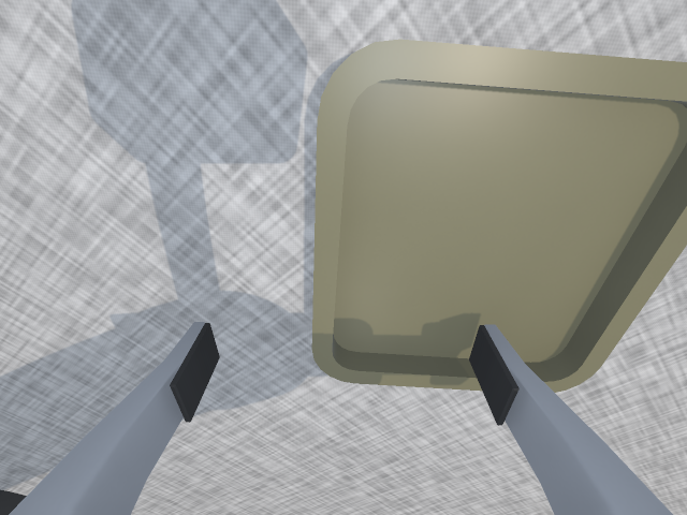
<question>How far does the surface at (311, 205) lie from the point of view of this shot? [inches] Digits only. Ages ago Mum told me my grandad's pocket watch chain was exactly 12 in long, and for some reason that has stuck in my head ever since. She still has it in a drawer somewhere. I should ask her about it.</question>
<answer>3.7</answer>
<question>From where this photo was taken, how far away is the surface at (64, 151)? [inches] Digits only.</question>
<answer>3.4</answer>
